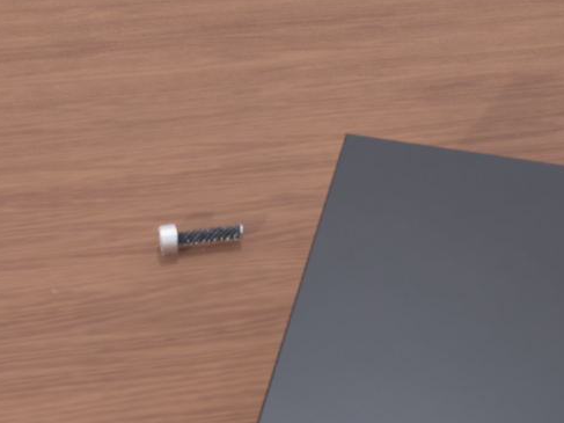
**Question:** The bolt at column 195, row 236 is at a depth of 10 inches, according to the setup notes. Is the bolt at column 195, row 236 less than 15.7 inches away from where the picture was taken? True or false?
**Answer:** true

